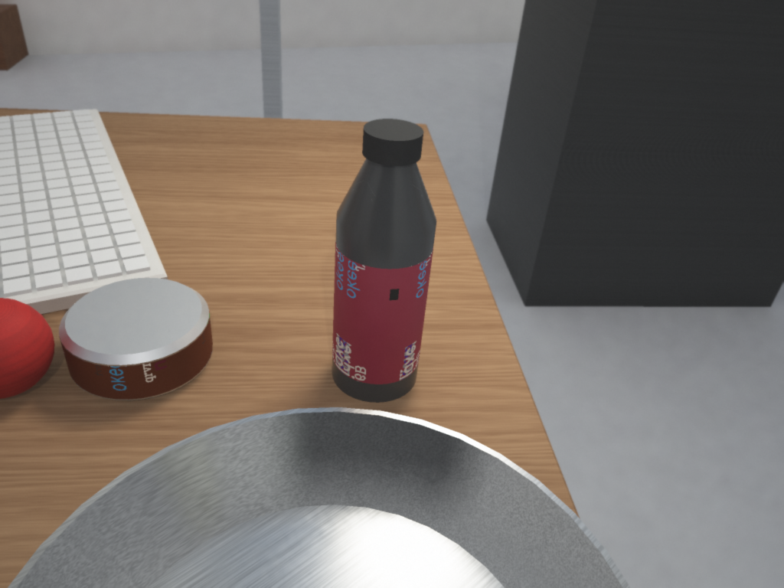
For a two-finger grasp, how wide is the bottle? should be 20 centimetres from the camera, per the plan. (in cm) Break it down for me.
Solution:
Depth ≈ 34.9 cm
Edge pixels: (335, 259), (431, 262)
Span in pixels = √((431 − 335)² + (262 − 259)²) = 96 px
Focal length ≈ 650 px
Physical span = depth × span in pixels / focal length = 34.9 × 96 / 650 = 5.2 cm
